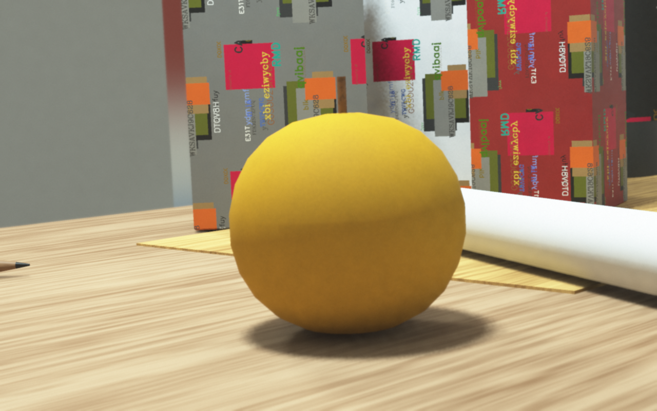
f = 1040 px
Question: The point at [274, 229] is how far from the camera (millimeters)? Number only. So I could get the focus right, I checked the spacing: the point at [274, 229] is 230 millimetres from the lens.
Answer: 230

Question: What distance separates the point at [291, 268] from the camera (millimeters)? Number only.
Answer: 230

